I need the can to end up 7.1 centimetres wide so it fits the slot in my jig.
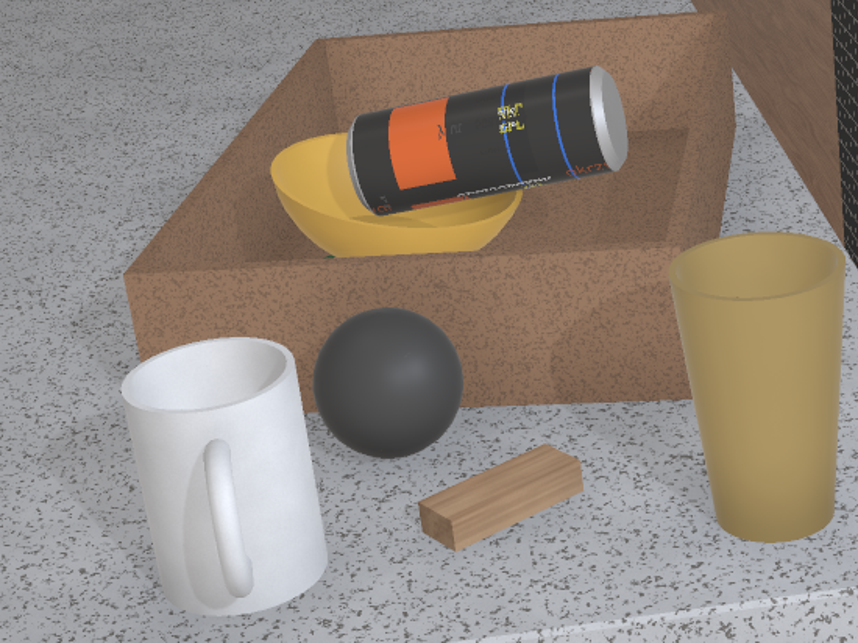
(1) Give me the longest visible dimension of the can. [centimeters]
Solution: 13.8
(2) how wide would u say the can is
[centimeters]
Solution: 5.1
